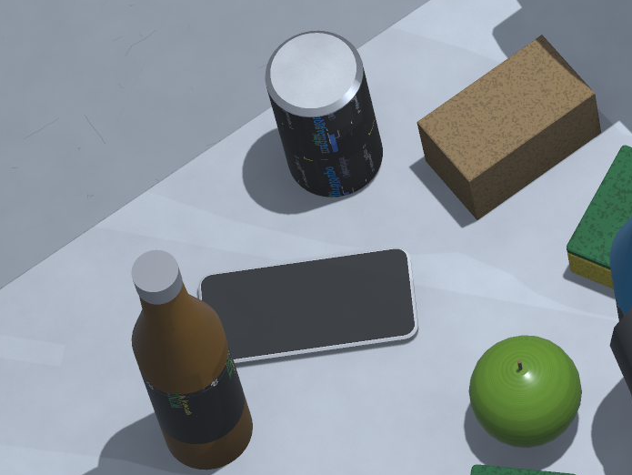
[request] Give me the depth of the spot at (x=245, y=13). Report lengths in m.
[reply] 4.46 m from the camera.
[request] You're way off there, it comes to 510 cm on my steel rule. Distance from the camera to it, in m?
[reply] I'll go with the given 5.1 m.
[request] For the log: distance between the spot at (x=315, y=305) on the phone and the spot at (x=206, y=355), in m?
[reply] It comes to 0.2 m.
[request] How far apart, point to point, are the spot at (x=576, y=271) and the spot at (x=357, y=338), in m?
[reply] Straight line: 0.18 m.
